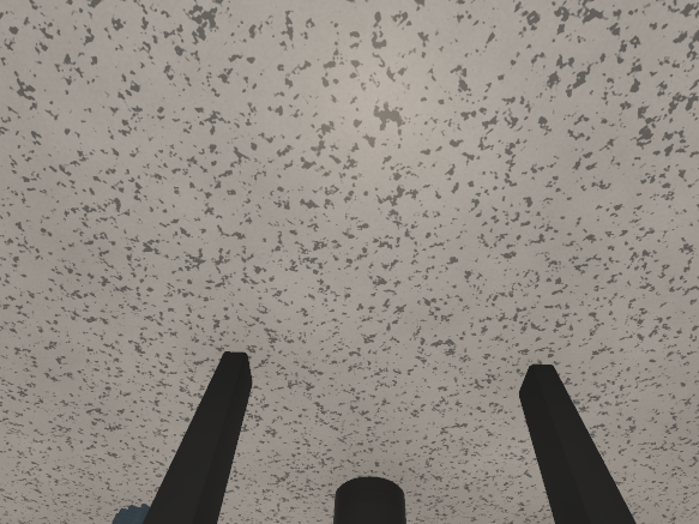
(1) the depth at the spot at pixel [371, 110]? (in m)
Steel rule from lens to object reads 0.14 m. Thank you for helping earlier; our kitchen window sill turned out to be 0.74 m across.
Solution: 0.14
